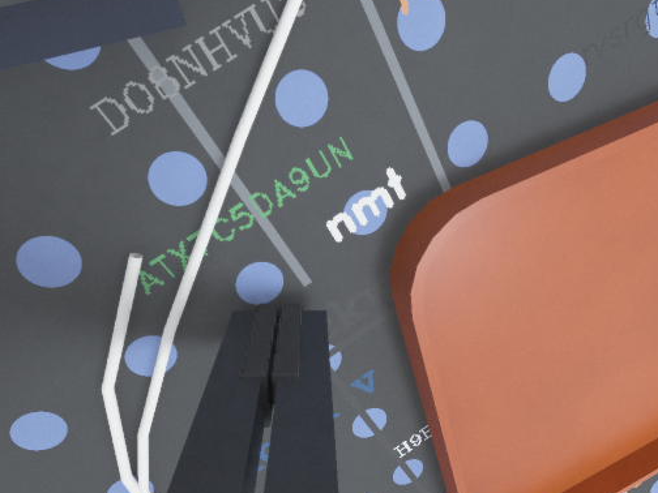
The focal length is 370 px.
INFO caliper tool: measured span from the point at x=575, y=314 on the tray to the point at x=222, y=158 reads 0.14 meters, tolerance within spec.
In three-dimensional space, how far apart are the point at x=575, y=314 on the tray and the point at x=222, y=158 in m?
0.14 meters

